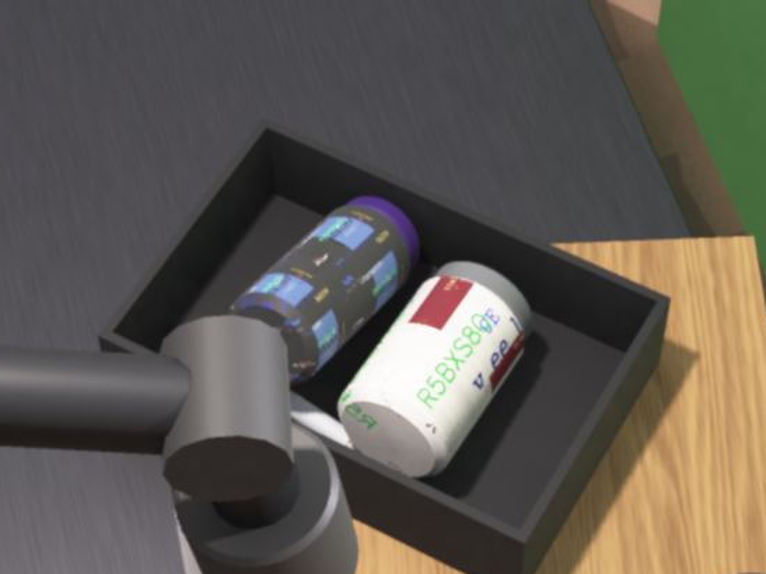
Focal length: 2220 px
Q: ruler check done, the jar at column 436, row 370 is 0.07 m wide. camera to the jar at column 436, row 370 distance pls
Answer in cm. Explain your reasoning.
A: Actual size ≈ 7.0 cm (your figure)
Opposite edges: (386, 333), (487, 402)
Apparent size = √((487 − 386)² + (402 − 333)²) = 122 px
Depth = focal length × actual size / apparent size = 2220 × 7.0 / 122 = 127.4 cm
